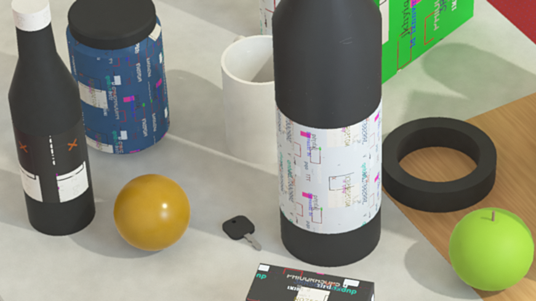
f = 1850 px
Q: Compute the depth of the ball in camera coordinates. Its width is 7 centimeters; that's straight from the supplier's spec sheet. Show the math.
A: Actual size ≈ 7.0 cm (given)
Edge pixels: (124, 185), (179, 239)
Apparent size = √((179 - 124)² + (239 - 185)²) = 77 px
Distance from the camera = focal length · actual size / apparent size = 1850 · 7.0 / 77 = 168.2 cm
